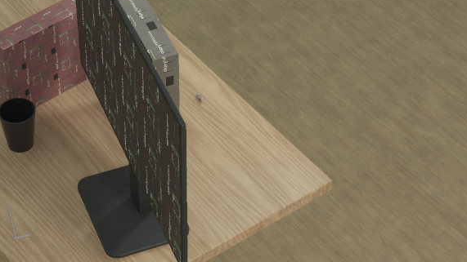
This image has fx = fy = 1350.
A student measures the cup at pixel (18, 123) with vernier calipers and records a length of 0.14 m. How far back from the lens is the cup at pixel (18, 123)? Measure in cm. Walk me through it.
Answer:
Real span = 14.0 cm (given)
Edges: (16, 98), (16, 152)
Span in the image = 152 - 98 = 54 px
Distance from the camera = focal length * real span / span in the image = 1350 * 14.0 / 54 = 350.0 cm
